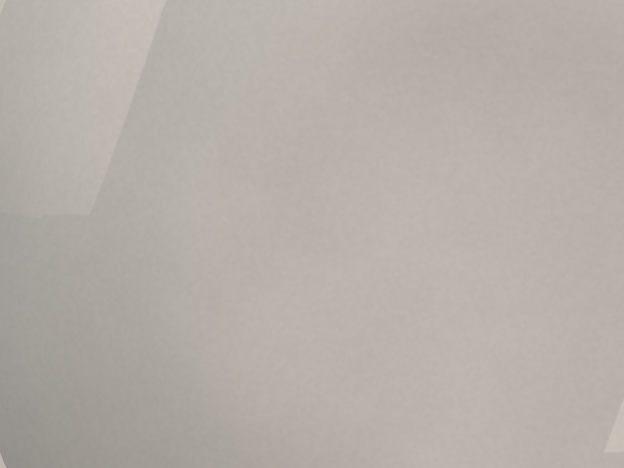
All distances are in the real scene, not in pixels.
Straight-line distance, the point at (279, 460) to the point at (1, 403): 4.1 centimetres.
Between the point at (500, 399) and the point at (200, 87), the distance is 5.9 centimetres.
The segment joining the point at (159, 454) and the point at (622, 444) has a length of 6.2 centimetres.
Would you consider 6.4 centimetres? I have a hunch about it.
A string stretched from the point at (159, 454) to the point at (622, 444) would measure 6.2 centimetres.
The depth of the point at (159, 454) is 31.3 centimetres.
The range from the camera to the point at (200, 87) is 32.5 centimetres.
